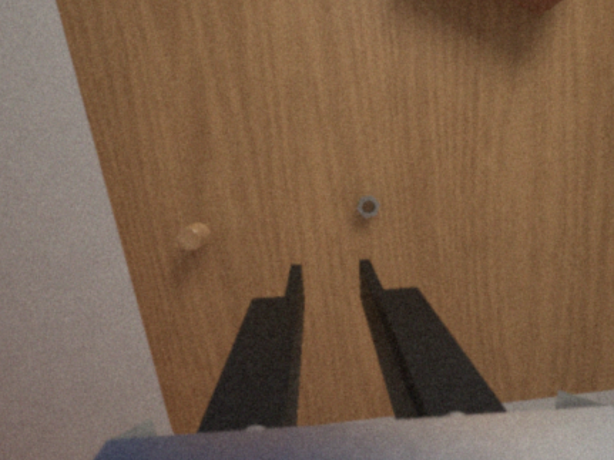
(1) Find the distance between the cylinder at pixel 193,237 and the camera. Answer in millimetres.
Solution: That's 254 mm.
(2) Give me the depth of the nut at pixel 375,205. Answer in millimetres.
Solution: 262 mm.
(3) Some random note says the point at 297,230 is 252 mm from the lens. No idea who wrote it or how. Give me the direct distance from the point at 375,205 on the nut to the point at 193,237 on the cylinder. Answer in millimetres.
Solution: roughly 142 mm
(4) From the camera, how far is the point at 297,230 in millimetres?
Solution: Roughly 276 mm.
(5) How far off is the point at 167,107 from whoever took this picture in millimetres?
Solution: The camera is 262 mm from the point at 167,107.
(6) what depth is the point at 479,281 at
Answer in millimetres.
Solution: Looks like 279 mm.
